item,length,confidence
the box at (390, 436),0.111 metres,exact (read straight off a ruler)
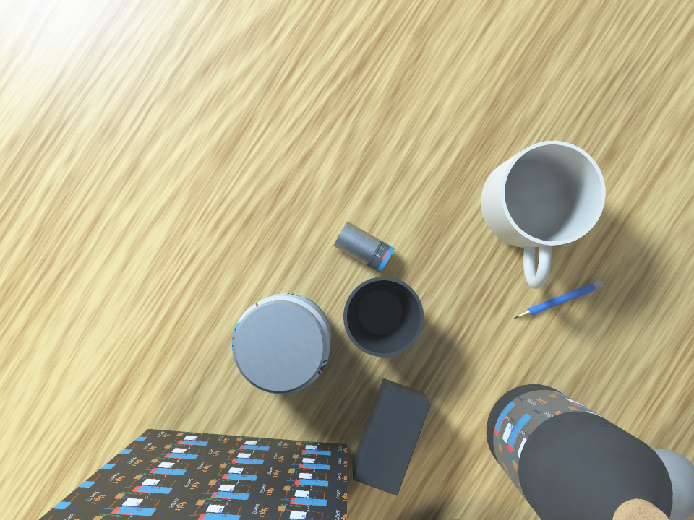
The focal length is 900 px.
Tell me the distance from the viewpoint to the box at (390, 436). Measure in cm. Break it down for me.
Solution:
Physical size = 11.1 cm (given)
Edge pixels: (372, 486), (408, 387)
Size in pixels = √((408 − 372)² + (486 − 387)²) = 105 px
Depth = focal length × physical size ÷ size in pixels = 900 × 11.1 ÷ 105 = 95.1 cm
